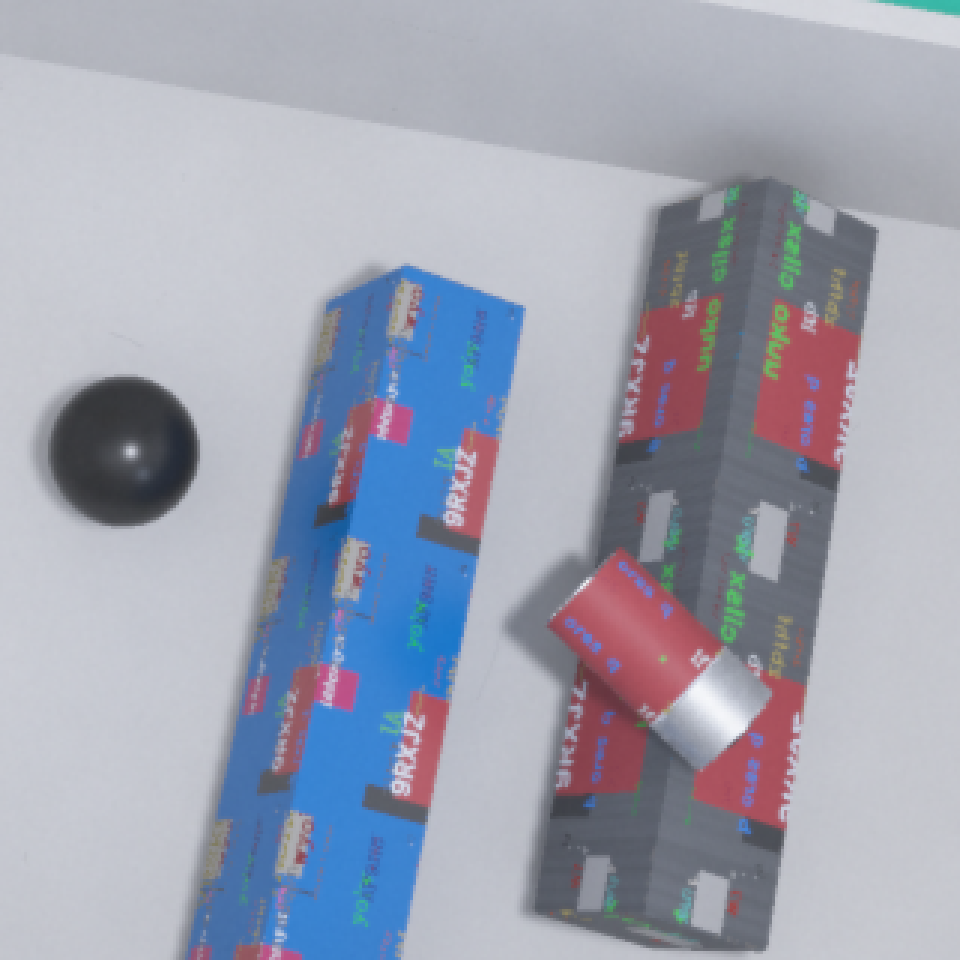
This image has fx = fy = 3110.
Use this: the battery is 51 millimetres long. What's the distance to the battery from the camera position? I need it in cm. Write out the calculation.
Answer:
Real size ~ 5.1 cm (given)
Edge pixels: (582, 584), (741, 737)
Size in pixels = sqrt((741 - 582)**2 + (737 - 584)**2) = 221 px
Depth = focal length * real size / size in pixels = 3110 * 5.1 / 221 = 71.8 cm
